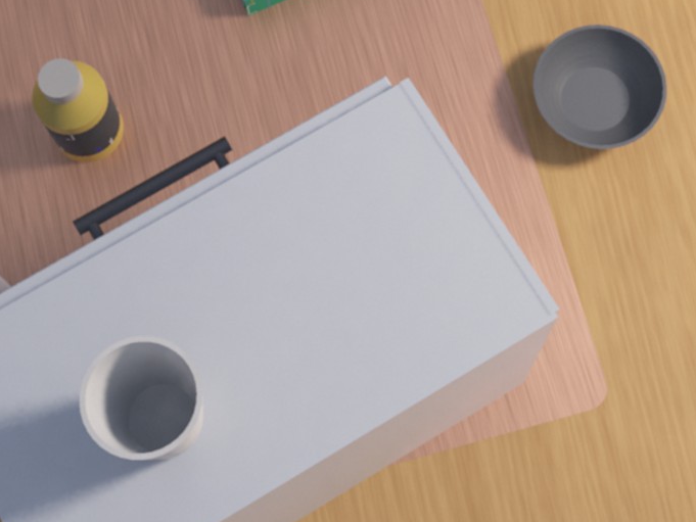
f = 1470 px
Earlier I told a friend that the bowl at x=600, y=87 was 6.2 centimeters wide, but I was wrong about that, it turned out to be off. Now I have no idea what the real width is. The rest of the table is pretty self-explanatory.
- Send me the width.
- Maybe 10.2 centimeters.
